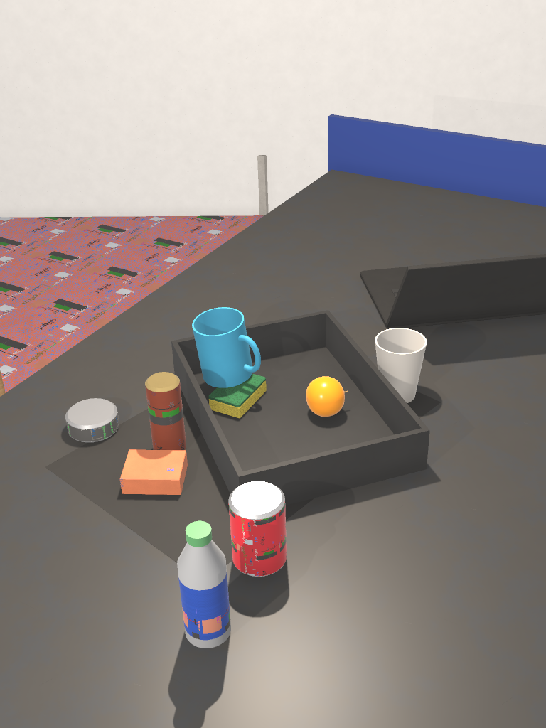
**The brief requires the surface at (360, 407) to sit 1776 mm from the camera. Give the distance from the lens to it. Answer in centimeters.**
150.3 cm

